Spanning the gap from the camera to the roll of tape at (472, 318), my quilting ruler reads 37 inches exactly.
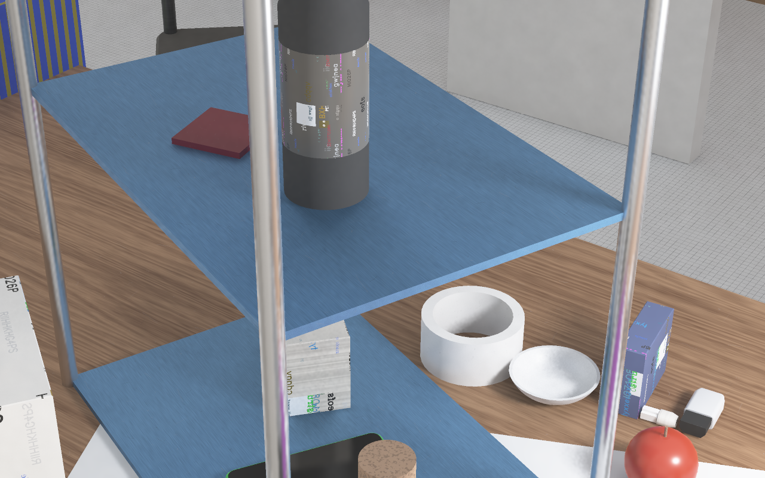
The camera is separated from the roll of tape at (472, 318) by 37 inches.
